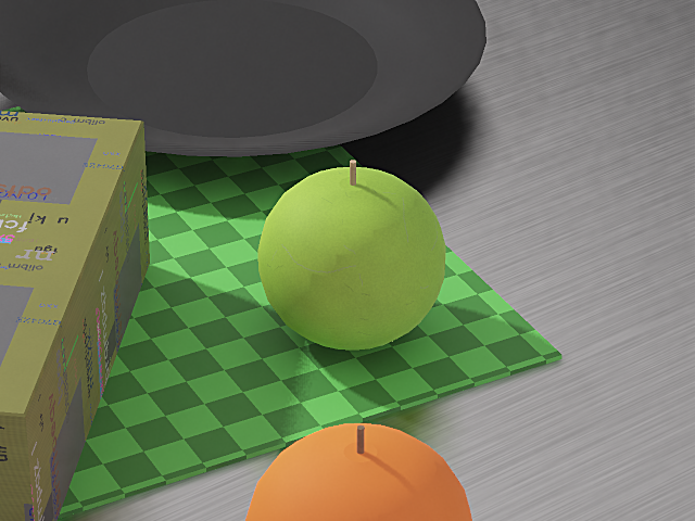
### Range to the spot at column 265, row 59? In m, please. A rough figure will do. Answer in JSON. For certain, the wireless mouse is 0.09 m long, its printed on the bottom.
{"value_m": 1.17}

